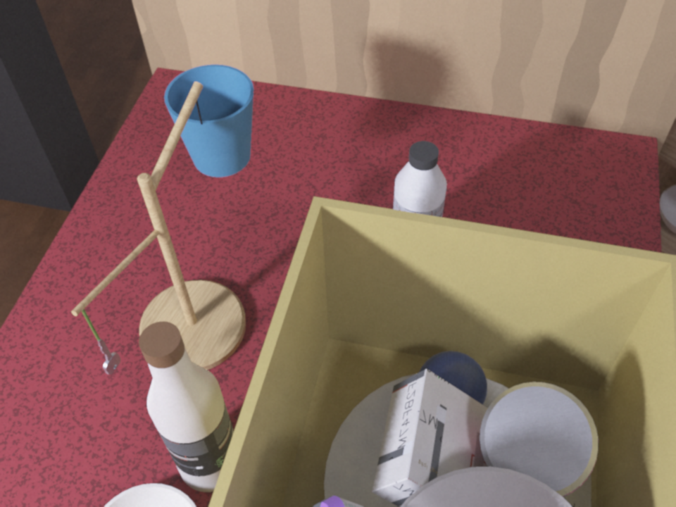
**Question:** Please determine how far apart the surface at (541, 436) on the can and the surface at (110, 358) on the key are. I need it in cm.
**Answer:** 37.5 centimetres

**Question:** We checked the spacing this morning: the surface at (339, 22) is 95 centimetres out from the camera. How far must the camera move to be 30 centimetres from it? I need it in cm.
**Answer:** 65 centimetres

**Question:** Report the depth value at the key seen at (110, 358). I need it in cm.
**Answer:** 65.9 centimetres

